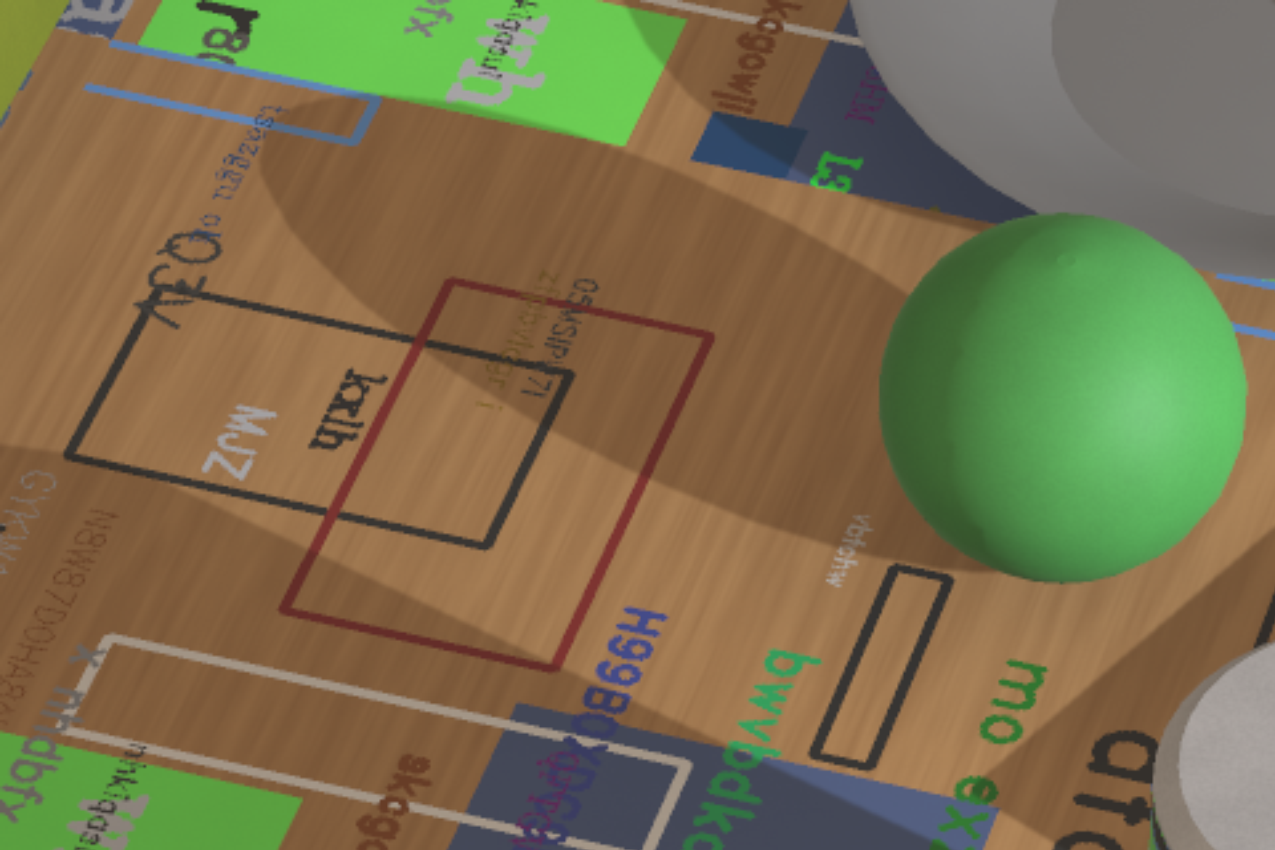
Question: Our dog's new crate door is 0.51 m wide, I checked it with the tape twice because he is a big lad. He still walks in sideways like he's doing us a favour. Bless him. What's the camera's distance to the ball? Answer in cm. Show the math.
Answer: Real size ≈ 6.5 cm
Opposite edges: (880, 398), (1244, 398)
Size in pixels = 1244 - 880 = 364 px
Focal length ≈ 7750 px
Distance from the camera = focal length × real size / size in pixels = 7750 × 6.5 / 364 = 138.4 cm
